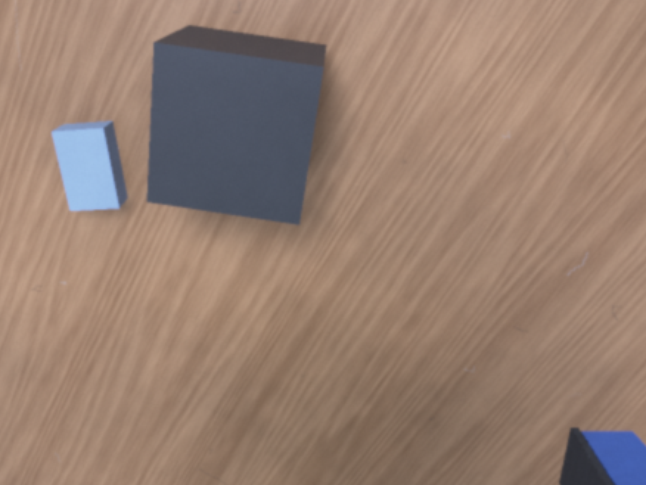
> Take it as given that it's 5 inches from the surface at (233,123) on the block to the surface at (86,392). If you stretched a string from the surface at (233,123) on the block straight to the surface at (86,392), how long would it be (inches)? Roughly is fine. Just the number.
5
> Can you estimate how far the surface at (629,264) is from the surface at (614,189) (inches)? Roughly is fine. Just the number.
1
